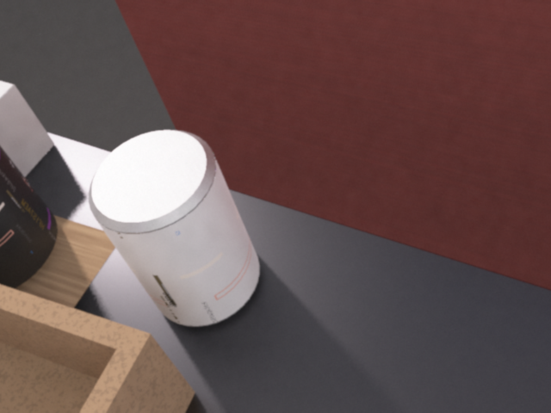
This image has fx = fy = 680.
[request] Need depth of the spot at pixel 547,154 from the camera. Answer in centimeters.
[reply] roughly 76.4 cm
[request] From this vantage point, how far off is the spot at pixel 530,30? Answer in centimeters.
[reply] roughly 65.1 cm
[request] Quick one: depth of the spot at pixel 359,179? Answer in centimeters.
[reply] roughly 98.7 cm
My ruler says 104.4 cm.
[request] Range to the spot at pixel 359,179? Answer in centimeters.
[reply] 104.4 cm
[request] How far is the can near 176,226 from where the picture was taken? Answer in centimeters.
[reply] roughly 37.4 cm
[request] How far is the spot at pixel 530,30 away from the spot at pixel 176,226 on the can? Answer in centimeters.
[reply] roughly 48.2 cm
